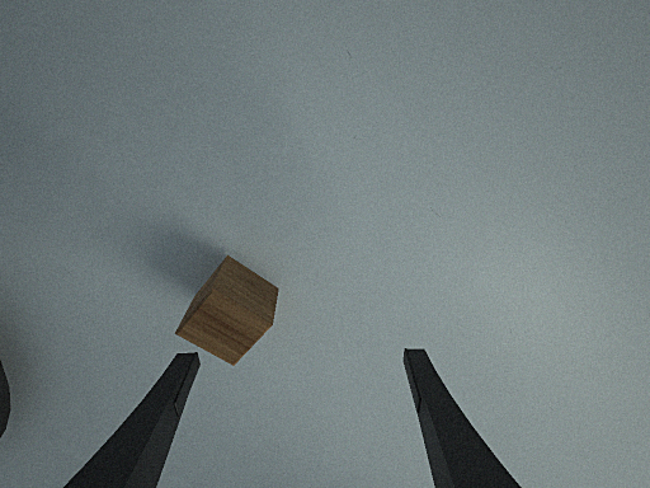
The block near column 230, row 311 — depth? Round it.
about 14 centimeters
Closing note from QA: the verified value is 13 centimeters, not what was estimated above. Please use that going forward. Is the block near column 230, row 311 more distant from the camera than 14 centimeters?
no
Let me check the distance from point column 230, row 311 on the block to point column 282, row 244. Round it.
about 4 centimeters
